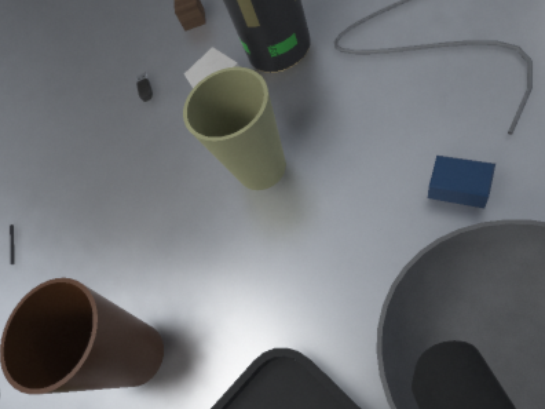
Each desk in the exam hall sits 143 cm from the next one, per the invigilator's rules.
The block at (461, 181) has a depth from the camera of 31.2 cm.
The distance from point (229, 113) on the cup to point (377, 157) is 12.9 cm.
